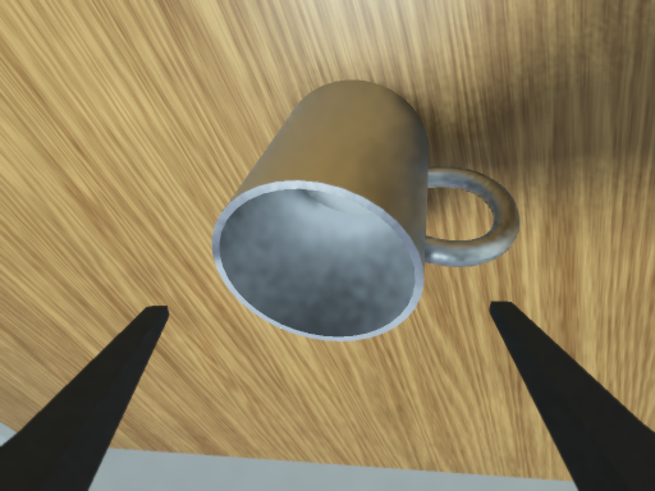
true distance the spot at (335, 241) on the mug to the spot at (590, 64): 140mm
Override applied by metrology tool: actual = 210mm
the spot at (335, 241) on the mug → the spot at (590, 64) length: 210mm
